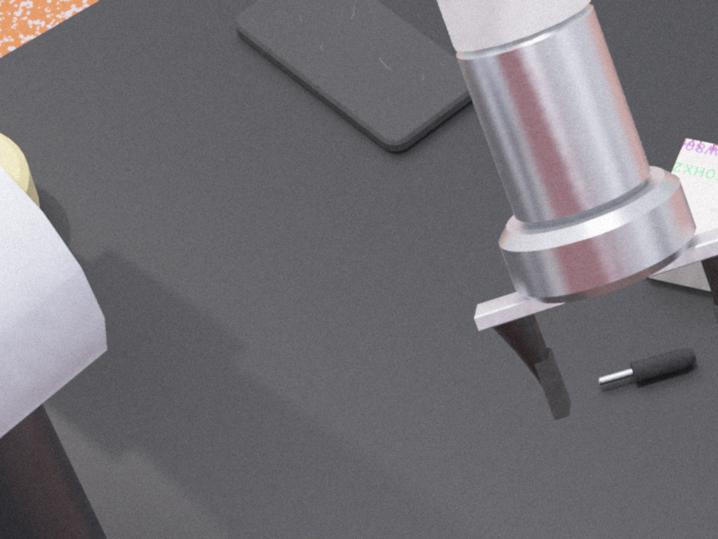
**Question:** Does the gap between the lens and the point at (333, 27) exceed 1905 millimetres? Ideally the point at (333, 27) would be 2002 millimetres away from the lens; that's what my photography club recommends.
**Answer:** No

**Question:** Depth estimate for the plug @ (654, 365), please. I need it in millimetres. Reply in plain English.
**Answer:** The depth of the plug @ (654, 365) is 1437 millimetres.

